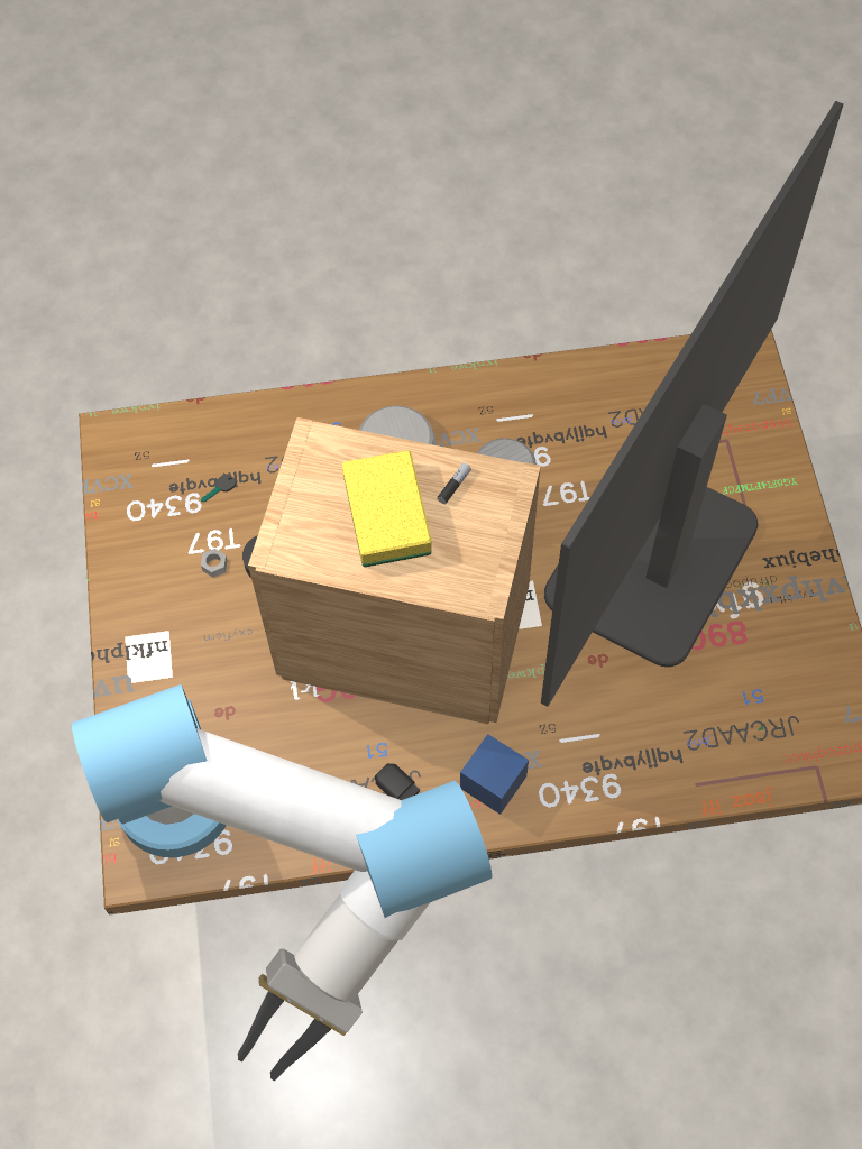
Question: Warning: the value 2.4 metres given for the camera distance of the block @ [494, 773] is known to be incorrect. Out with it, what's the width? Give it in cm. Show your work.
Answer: Distance from the camera ≈ 154.9 cm
Opposite edges: (471, 758), (516, 788)
Size in pixels = sqrt((516 - 471)^2 + (788 - 758)^2) = 54 px
Focal length ≈ 1550 px
True size = distance from the camera * size in pixels / focal length = 154.9 * 54 / 1550 = 5.4 cm
